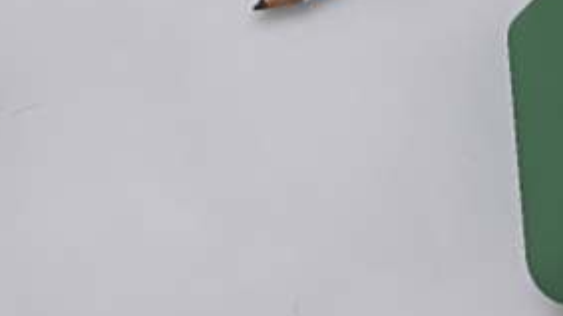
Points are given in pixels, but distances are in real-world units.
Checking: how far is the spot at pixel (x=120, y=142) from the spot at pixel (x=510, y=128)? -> Approximately 10.2 cm.
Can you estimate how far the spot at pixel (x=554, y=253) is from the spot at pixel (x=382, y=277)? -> Approximately 4.1 cm.
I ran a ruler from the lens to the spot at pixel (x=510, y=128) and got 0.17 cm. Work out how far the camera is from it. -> That 0.17 cm doesn't fit this picture. I'd estimate 21.2 cm.
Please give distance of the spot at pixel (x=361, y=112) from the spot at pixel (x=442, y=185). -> Approximately 2.8 cm.
